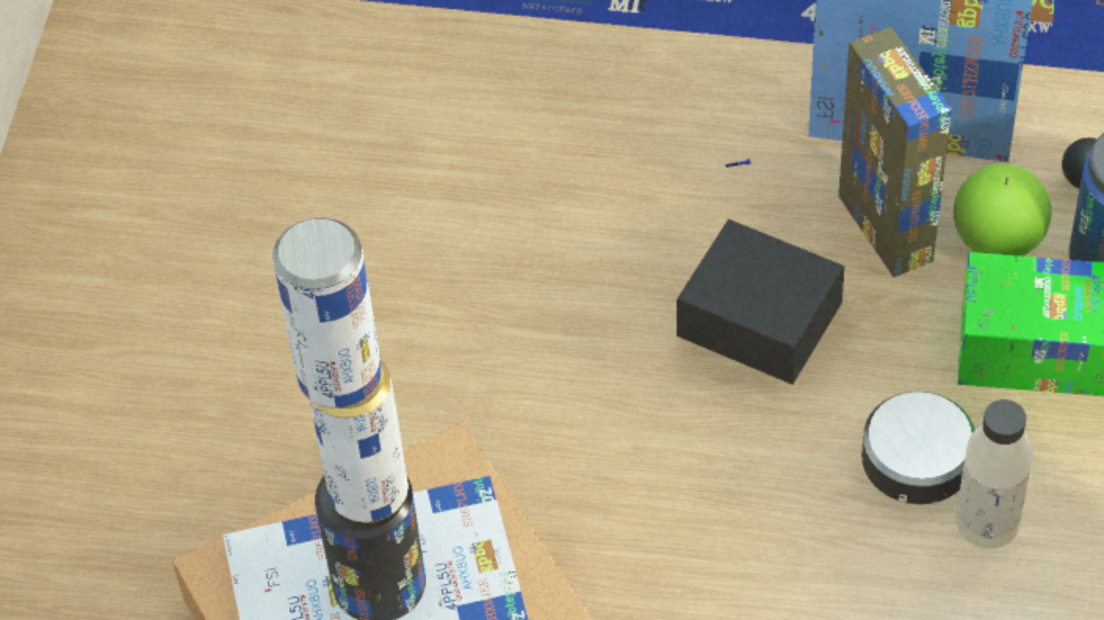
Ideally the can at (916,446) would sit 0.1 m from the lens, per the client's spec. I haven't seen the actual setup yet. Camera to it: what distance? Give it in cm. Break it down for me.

Physical size ≈ 7.7 cm
Endpoints: (862, 433), (963, 458)
Size in the image = √((963 - 862)² + (458 - 433)²) = 104 px
Focal length ≈ 2790 px
Depth = focal length · physical size / size in the image = 2790 · 7.7 / 104 = 206.6 cm
